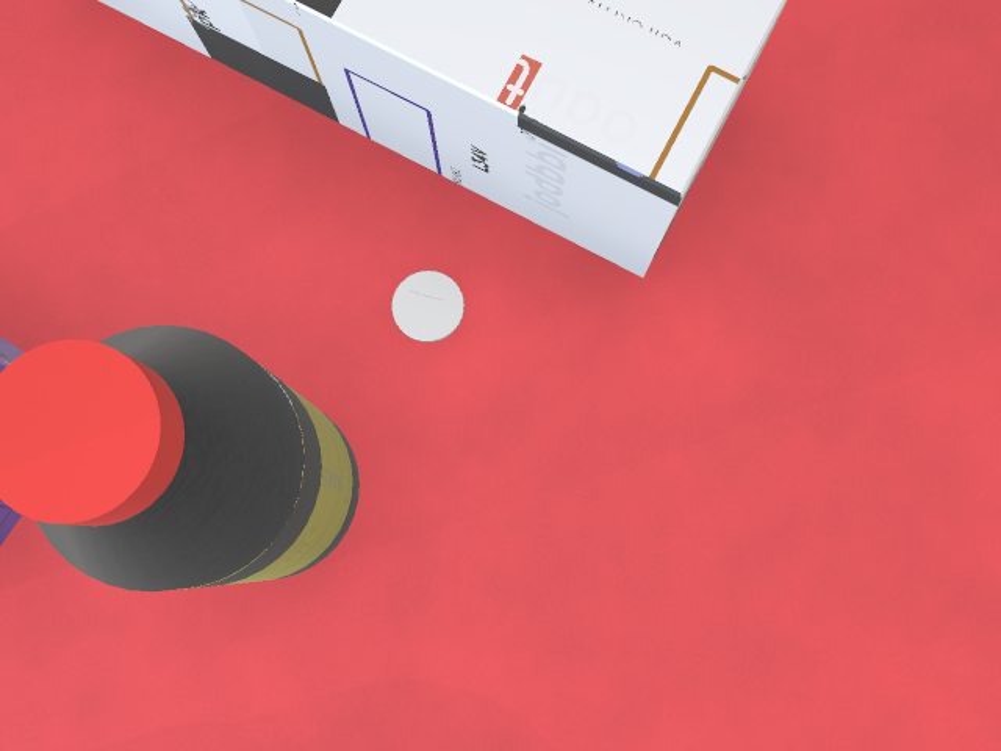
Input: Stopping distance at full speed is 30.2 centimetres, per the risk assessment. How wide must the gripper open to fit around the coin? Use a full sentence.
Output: The coin measures 2.2 centimetres across.
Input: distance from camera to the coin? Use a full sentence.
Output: The z-distance from the camera to the coin is 32.5 centimetres.
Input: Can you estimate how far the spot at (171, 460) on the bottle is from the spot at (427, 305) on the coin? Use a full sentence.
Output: The segment joining the spot at (427, 305) on the coin and the spot at (171, 460) on the bottle has a length of 15.2 centimetres.
